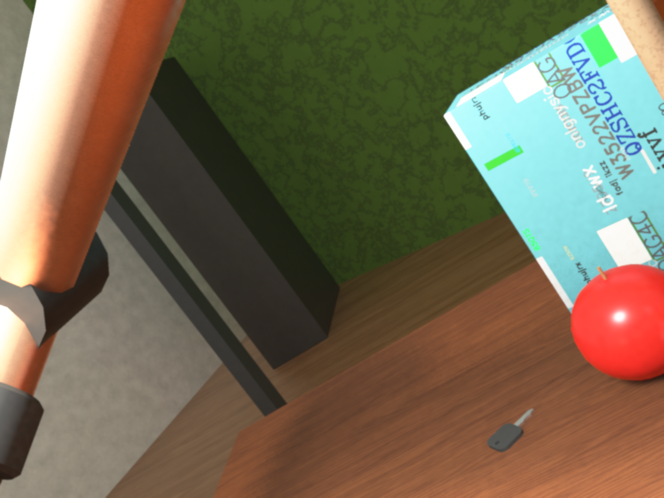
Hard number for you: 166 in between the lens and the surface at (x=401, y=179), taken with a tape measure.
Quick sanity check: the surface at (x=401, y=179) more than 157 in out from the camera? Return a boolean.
true
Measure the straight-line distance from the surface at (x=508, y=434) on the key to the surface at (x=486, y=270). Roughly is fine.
around 112 in
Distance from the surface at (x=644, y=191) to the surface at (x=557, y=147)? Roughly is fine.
around 4 in
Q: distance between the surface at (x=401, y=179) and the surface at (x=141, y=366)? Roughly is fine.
around 71 in
